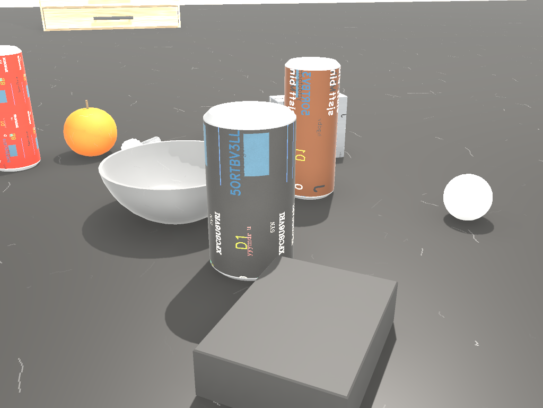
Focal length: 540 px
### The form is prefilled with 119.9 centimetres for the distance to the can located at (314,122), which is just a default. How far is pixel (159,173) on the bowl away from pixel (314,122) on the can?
16.8 centimetres

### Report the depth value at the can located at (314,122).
50.6 centimetres

